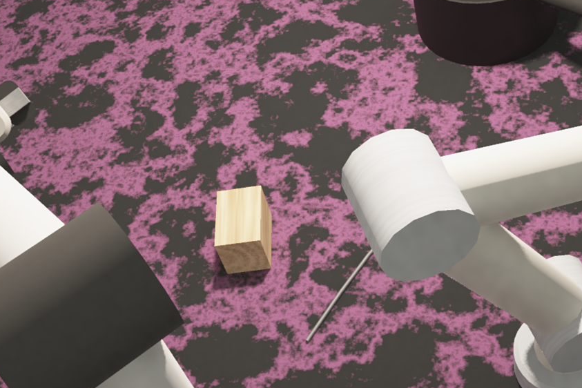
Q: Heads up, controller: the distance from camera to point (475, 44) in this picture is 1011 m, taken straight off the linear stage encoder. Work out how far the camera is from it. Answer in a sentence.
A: That 1011 m doesn't fit this picture. I'd estimate 1011 mm.
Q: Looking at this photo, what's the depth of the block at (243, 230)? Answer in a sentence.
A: I'd estimate 894 mm.
